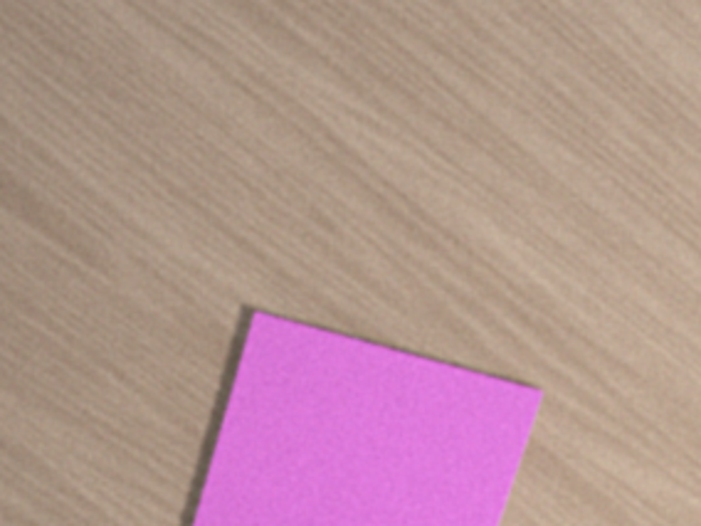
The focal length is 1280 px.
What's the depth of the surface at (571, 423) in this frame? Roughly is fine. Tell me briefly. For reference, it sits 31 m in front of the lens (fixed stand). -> I think there's been a mix-up: it looks like 31 centimetres, not 31 m.
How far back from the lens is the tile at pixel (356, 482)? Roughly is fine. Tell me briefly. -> Approximately 31 centimetres.
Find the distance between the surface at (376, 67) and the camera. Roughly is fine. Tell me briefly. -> Somewhere near 29 centimetres.
